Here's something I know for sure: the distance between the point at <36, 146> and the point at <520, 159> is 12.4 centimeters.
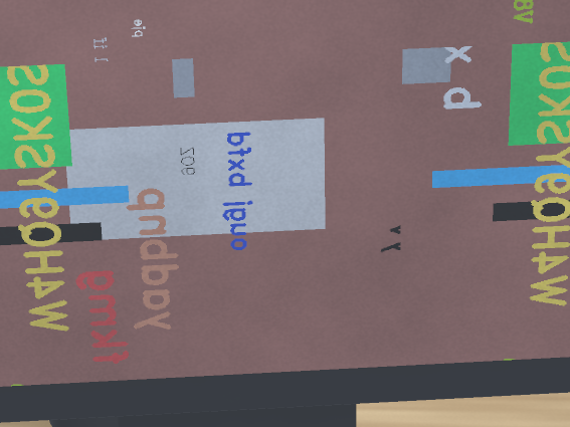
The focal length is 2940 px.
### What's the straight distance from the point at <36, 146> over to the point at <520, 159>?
12.4 centimeters

